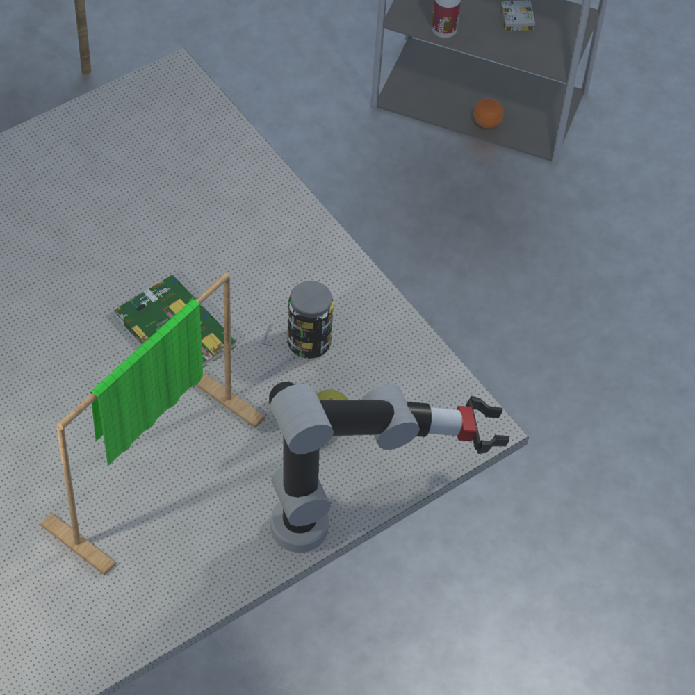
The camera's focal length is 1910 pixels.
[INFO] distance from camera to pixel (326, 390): 3.62 m
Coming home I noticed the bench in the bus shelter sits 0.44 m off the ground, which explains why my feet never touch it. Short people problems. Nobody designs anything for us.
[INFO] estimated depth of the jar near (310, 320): 3.64 m
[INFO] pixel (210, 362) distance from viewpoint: 3.73 m
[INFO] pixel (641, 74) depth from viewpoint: 5.49 m
